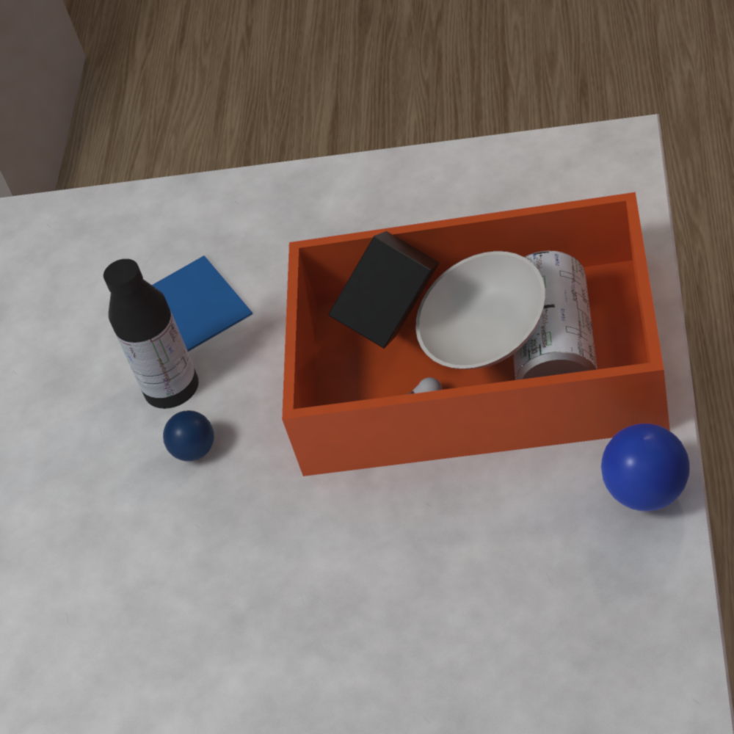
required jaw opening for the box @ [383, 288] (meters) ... 0.06
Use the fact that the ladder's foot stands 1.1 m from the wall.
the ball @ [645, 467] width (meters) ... 0.07
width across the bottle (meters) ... 0.05
